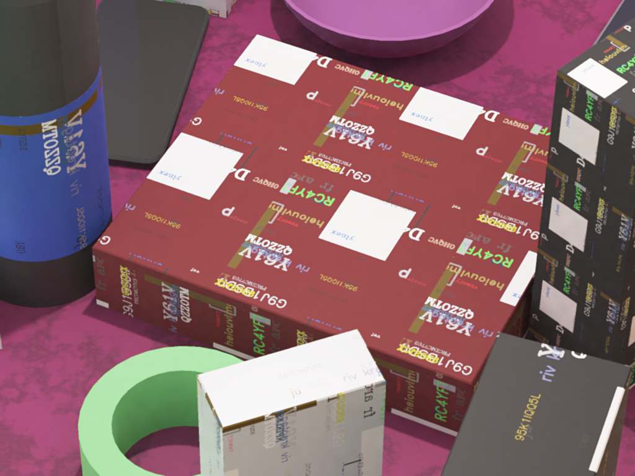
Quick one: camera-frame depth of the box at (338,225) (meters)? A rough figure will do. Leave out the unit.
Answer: 1.4
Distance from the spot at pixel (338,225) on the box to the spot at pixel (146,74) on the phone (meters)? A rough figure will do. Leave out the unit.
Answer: 0.2
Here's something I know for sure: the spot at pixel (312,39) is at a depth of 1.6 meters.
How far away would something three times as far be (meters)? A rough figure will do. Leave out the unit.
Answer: 4.8
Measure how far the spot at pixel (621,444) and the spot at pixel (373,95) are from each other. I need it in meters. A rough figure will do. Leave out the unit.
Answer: 0.3
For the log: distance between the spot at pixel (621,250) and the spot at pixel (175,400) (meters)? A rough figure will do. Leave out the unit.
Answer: 0.3
